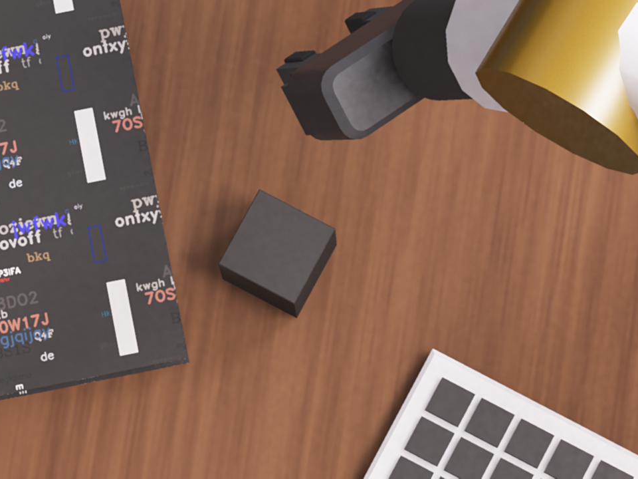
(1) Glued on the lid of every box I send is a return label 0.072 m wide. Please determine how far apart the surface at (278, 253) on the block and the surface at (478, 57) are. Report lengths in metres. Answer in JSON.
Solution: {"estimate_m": 0.241}
